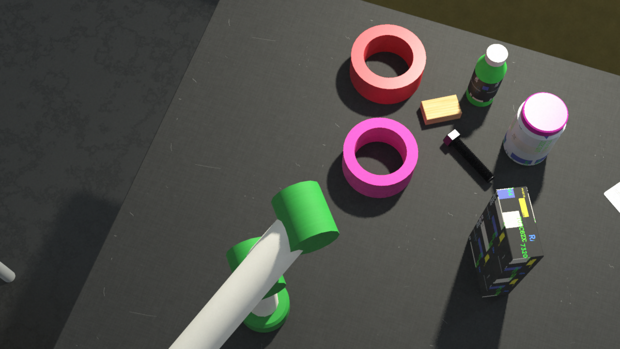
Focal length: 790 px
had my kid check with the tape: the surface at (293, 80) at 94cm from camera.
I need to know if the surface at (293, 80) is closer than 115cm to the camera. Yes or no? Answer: Yes.
